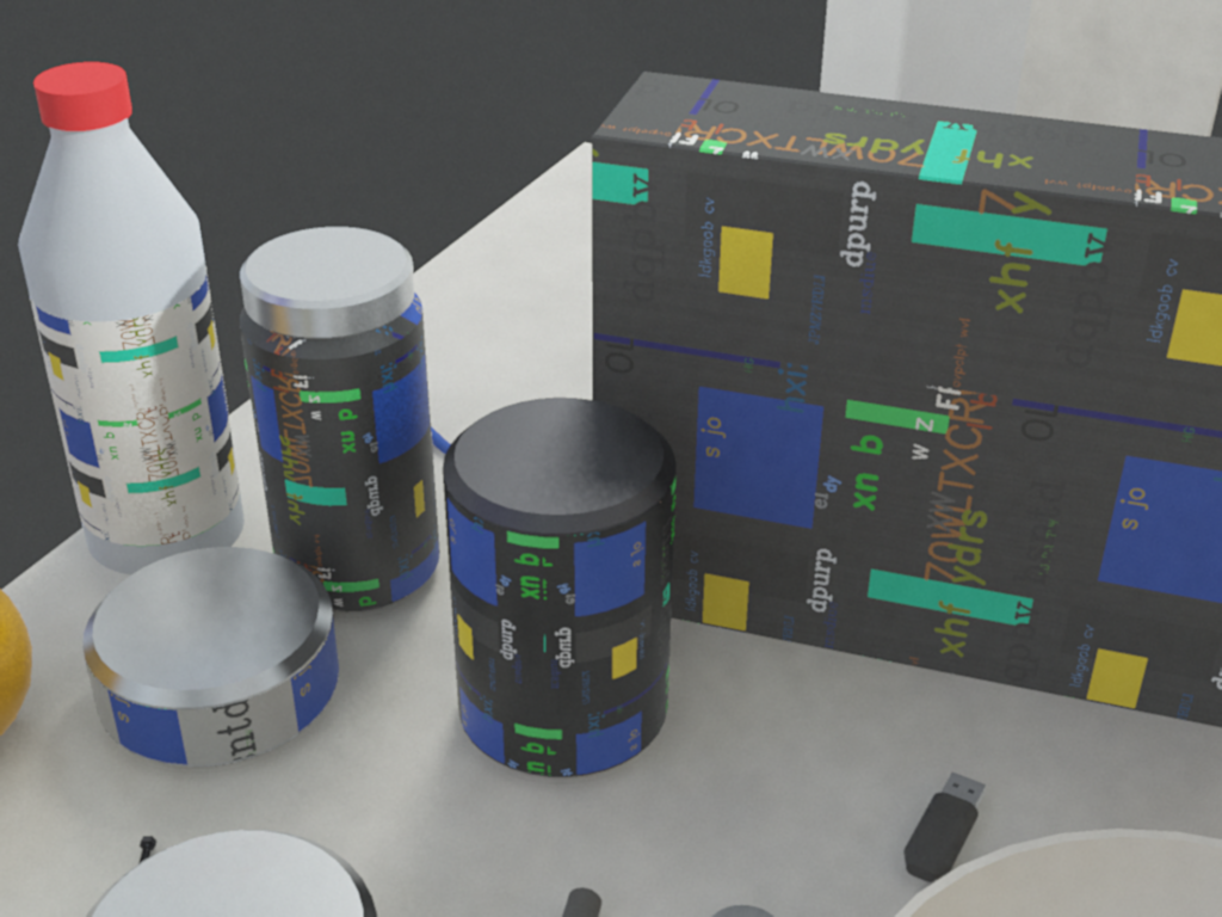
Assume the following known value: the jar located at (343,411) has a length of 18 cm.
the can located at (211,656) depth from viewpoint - 67.2 cm
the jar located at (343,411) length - 18 cm
